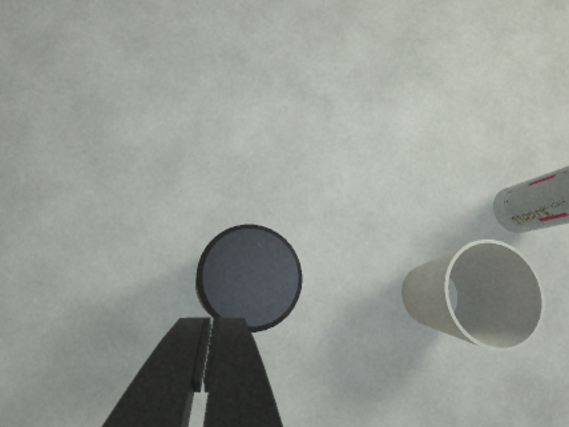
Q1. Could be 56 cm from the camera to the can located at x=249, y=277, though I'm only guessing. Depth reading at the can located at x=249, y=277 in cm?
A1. About 25.6 centimetres.

